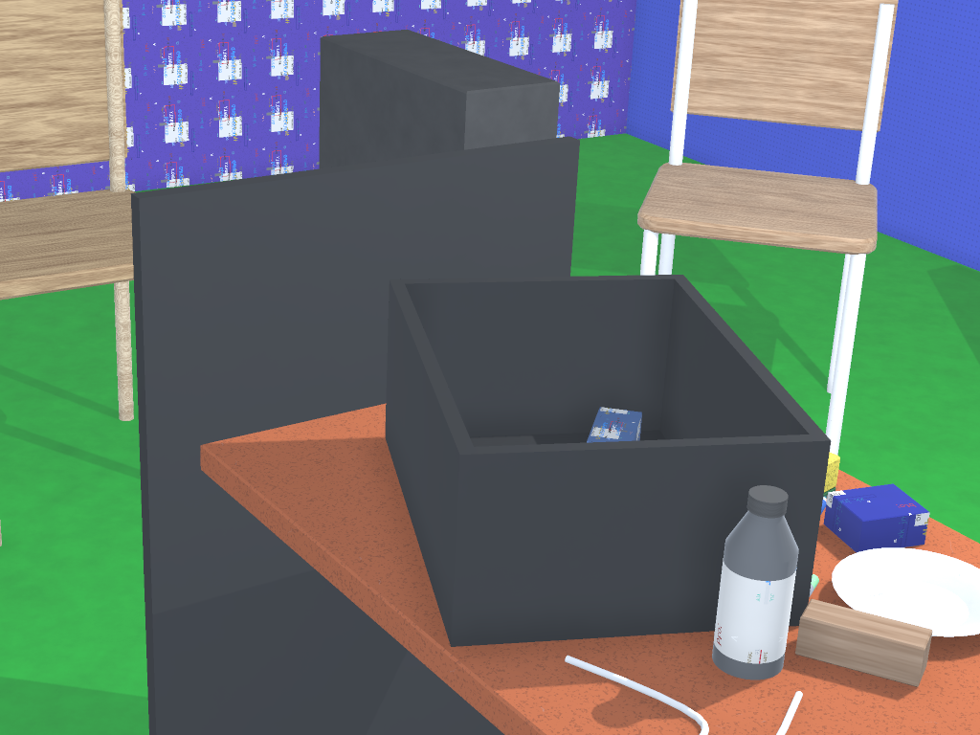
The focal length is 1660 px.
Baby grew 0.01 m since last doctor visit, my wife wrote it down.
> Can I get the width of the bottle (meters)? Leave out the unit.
0.06
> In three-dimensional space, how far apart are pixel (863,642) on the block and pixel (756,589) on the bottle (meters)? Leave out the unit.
0.11
